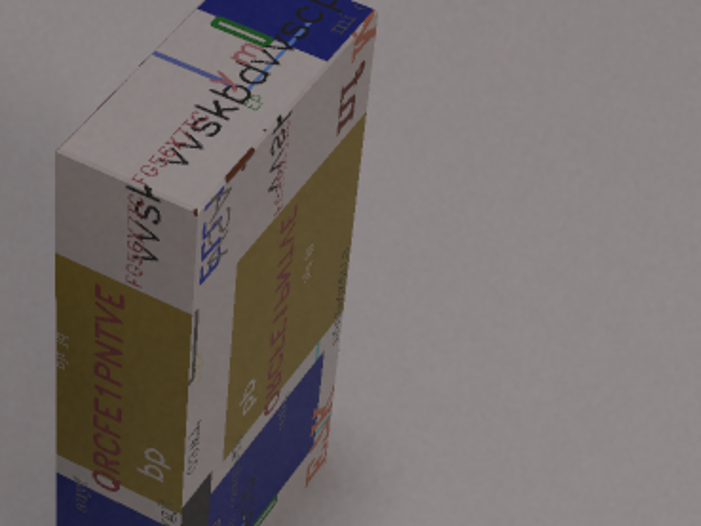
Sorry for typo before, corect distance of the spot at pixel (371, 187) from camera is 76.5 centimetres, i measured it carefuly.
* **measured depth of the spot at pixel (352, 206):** 61.1 centimetres
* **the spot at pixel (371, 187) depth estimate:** 76.5 centimetres
